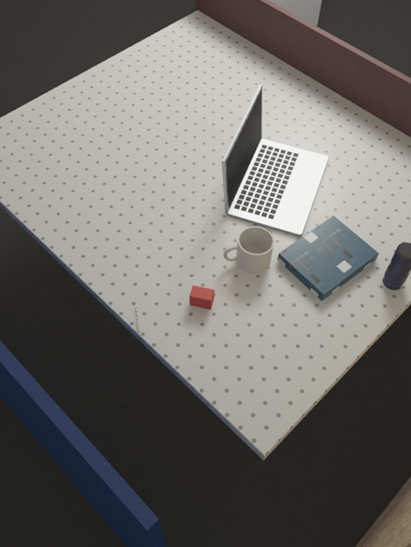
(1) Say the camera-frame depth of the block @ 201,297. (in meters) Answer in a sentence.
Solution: The depth is 1.36 meters.
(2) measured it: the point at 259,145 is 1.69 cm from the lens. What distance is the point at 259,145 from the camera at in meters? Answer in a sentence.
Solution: Roughly 1.69 meters. The 1.69 cm figure must have the wrong number or unit.
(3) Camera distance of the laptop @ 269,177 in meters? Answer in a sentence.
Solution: It's roughly 1.62 meters from the lens.
